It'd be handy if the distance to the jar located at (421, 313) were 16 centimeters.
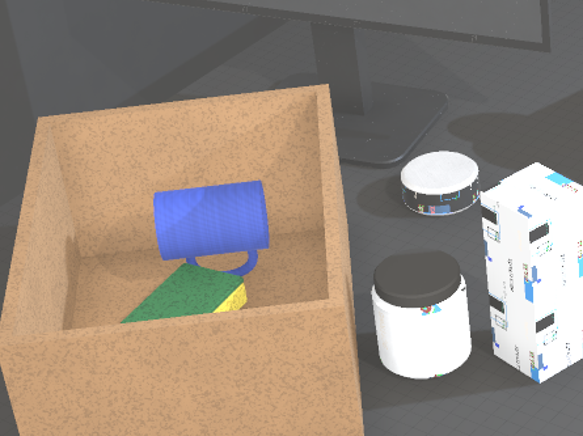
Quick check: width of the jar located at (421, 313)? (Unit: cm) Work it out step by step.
Distance ≈ 179.4 cm
Opposite edges: (375, 318), (466, 309)
Apparent size = sqrt((466 - 375)^2 + (318 - 309)^2) = 91 px
Focal length ≈ 1910 px
Physical size = distance * apparent size / focal length = 179.4 * 91 / 1910 = 8.5 cm
